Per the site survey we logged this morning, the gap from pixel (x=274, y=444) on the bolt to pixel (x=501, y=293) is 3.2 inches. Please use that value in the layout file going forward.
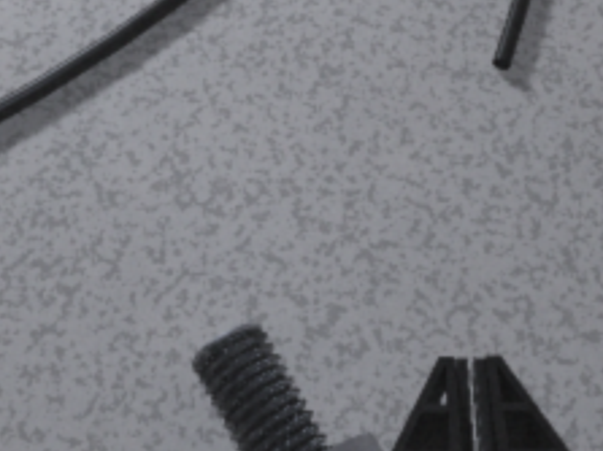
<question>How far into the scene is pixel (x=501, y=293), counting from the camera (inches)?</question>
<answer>Depth: 9.7 inches.</answer>
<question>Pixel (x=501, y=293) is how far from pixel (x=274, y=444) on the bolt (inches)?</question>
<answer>According to the information above, 3.2 inches.</answer>
